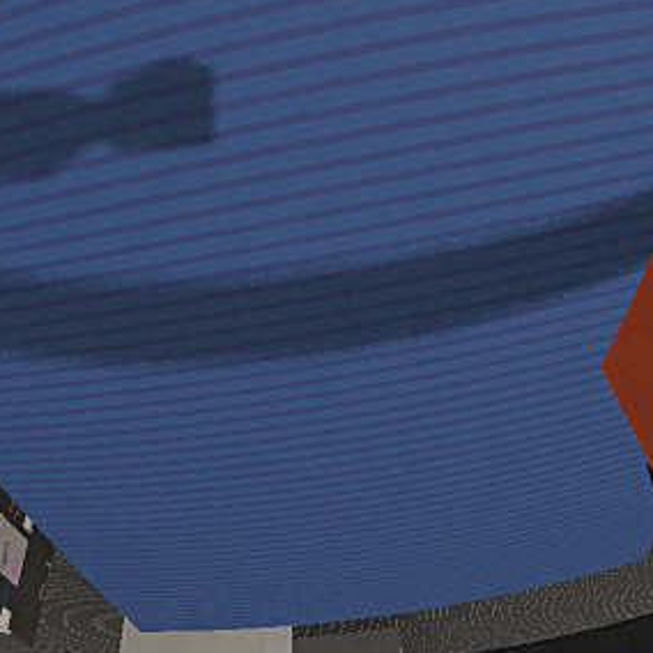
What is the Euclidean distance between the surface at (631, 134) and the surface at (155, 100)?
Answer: 23.7 cm
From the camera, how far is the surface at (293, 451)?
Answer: 46.4 cm
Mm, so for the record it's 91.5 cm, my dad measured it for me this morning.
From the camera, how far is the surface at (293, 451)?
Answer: 91.5 cm
